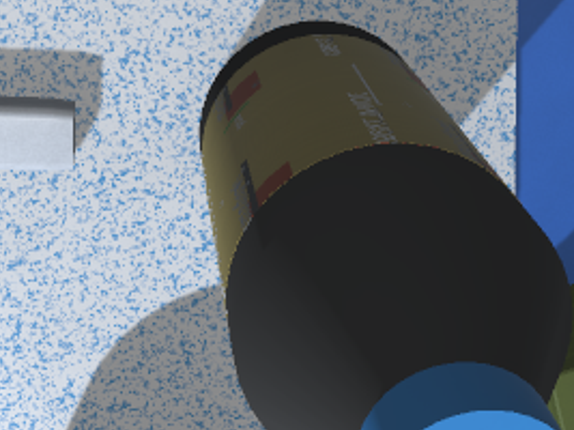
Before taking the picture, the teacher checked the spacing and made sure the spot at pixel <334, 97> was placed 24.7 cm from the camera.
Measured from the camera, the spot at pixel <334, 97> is 24.7 cm away.
